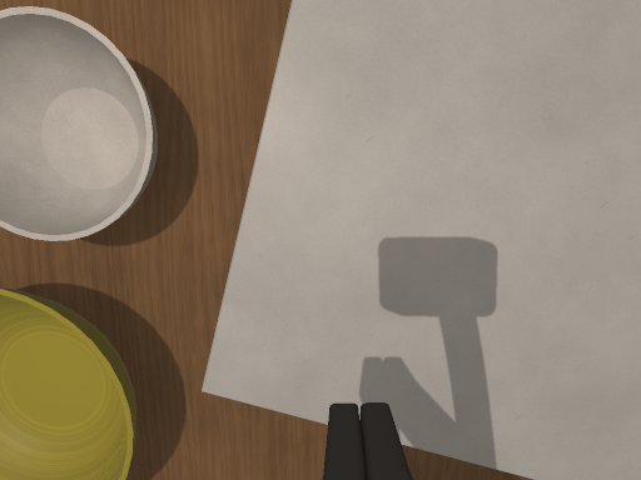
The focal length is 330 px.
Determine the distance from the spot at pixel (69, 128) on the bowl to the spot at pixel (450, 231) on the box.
around 21 centimetres

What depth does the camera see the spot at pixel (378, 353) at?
around 16 centimetres

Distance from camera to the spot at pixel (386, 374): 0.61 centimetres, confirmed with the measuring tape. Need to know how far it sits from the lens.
I think there's been a mix-up: it looks like 16 centimetres, not 0.61 centimetres.

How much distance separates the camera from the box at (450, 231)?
around 15 centimetres

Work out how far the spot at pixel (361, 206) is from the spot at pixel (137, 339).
around 16 centimetres

